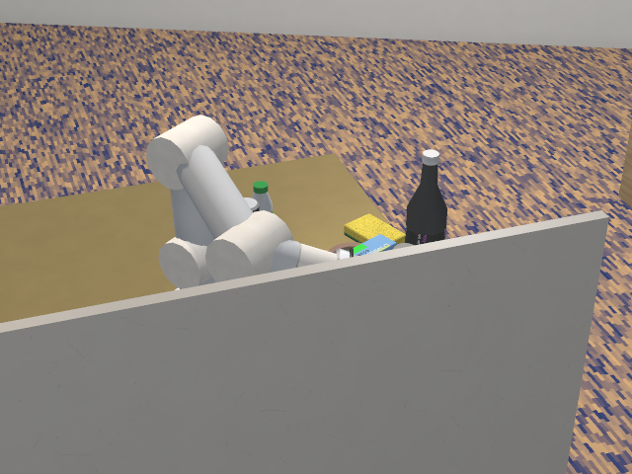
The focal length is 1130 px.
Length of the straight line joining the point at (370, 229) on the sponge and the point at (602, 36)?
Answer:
About 3.12 m.
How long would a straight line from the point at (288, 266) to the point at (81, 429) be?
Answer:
It's about 0.44 m.
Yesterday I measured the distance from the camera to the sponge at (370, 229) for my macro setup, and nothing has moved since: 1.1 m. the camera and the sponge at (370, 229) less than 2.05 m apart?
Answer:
yes
